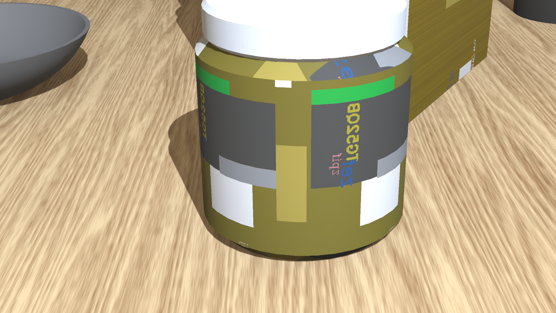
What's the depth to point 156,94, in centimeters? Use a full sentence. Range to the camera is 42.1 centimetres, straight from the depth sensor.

The camera is separated from point 156,94 by 42.1 centimetres.

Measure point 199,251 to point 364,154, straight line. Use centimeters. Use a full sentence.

Point 199,251 and point 364,154 are 6.9 centimetres apart.

